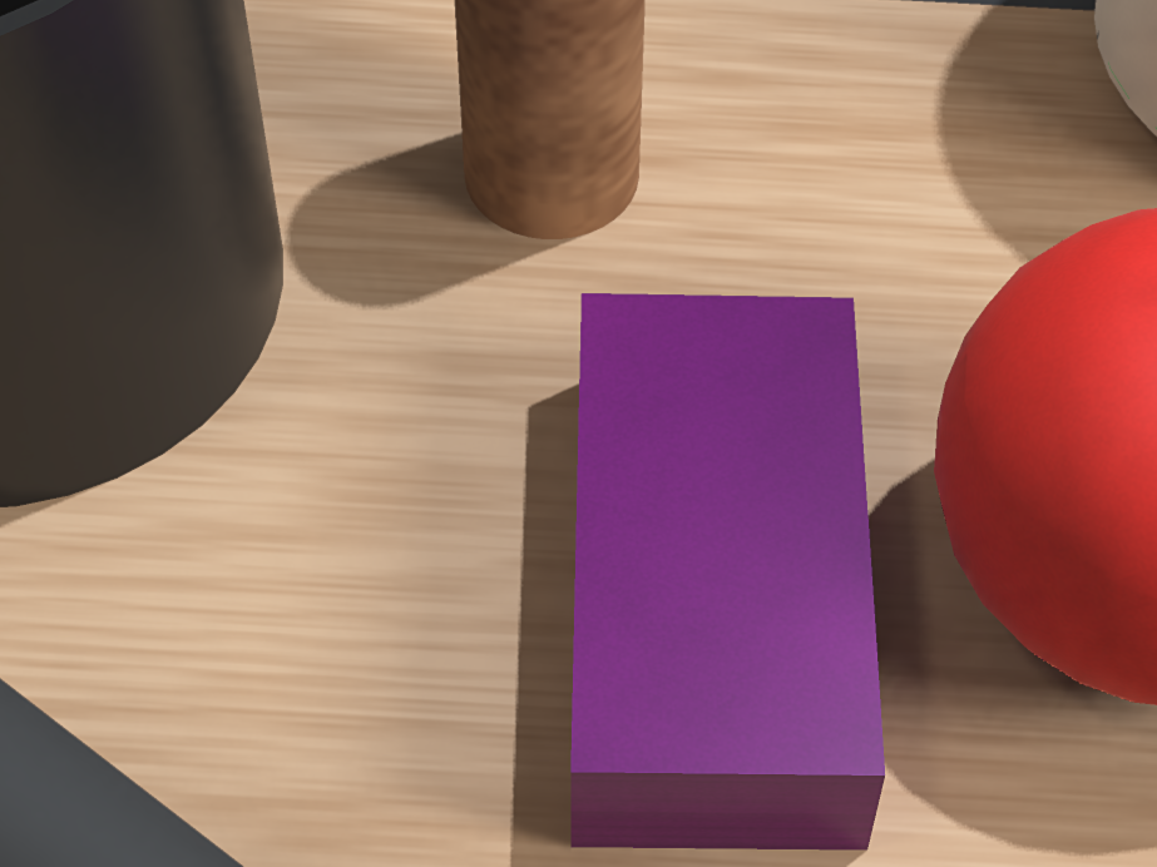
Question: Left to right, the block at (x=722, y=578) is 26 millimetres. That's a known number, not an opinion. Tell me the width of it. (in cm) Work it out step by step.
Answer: True size = 2.6 cm (given)
No estimate is needed, so the answer is 2.6 cm.
